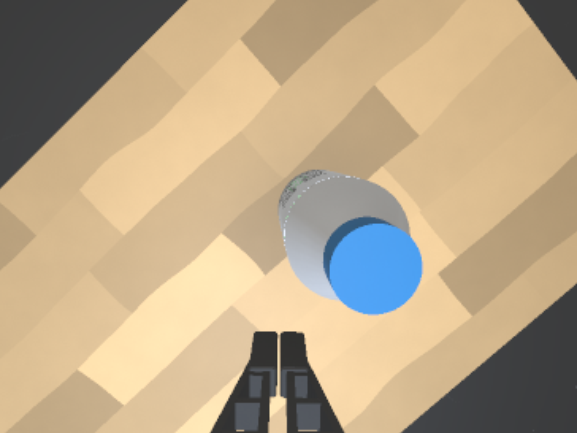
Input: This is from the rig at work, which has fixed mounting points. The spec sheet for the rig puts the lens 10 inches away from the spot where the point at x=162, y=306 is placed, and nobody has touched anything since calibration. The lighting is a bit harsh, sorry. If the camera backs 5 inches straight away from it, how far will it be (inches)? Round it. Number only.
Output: 15
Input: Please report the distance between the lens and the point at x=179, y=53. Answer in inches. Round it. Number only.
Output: 9
